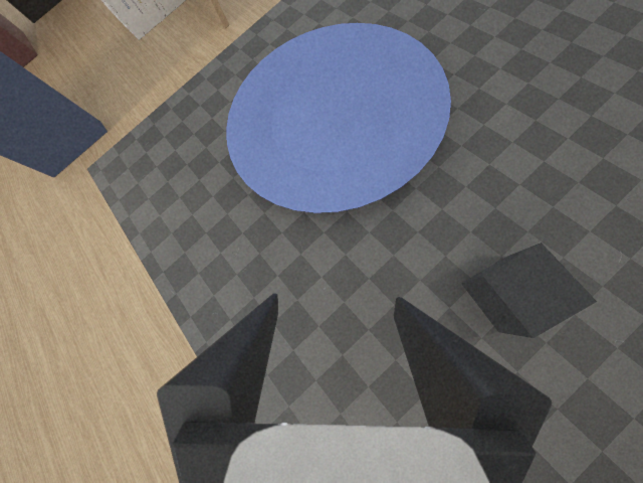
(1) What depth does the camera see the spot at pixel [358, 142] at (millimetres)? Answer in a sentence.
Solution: It's about 261 mm away.
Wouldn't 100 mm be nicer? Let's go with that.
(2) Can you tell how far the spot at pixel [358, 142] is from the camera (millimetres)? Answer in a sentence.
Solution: That's 261 mm.
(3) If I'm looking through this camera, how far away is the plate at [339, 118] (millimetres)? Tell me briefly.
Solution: Somewhere near 274 mm.
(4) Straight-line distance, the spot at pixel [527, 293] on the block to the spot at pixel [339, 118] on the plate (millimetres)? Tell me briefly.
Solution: Around 235 mm.
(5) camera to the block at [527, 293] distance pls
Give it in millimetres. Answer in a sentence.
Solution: I'd estimate 160 mm.
